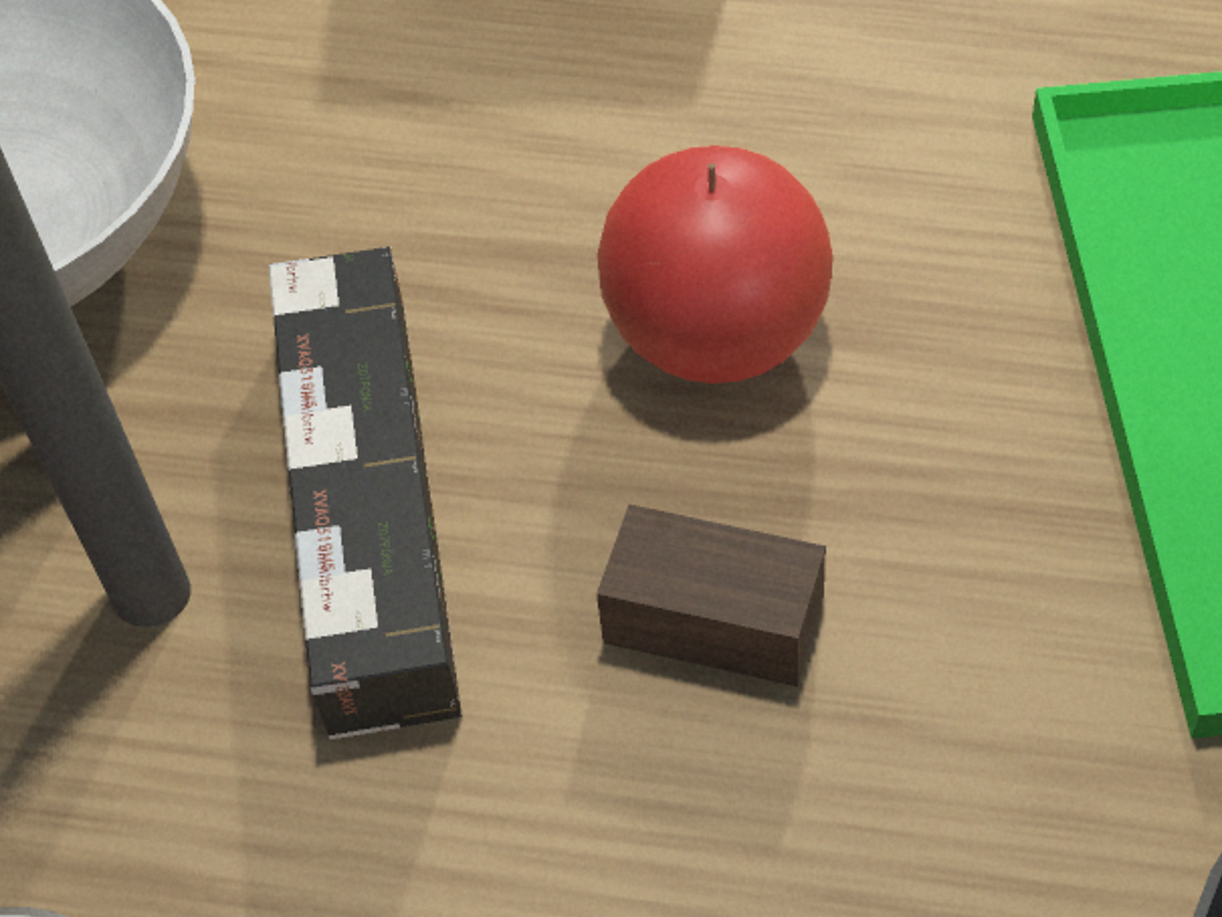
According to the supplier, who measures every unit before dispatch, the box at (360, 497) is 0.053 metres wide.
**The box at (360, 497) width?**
0.053 metres.

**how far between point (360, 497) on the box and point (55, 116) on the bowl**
0.296 metres.

